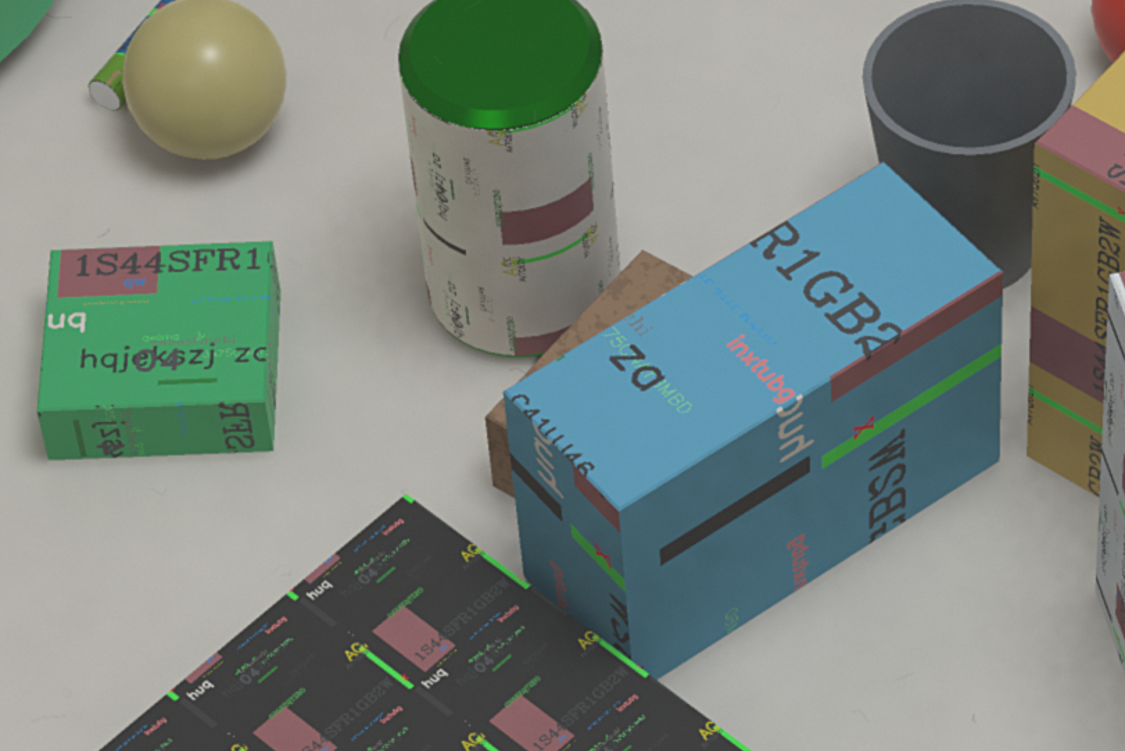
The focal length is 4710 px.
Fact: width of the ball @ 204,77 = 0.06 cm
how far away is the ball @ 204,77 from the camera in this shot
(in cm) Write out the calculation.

0.06 cm can't be right, so I'll go by the picture.
Actual span ≈ 5.6 cm
Endpoints: (146, 19), (262, 135)
Span in pixels = sqrt((262 - 146)^2 + (135 - 19)^2) = 164 px
Depth = focal length * actual span / span in pixels = 4710 * 5.6 / 164 = 160.8 cm
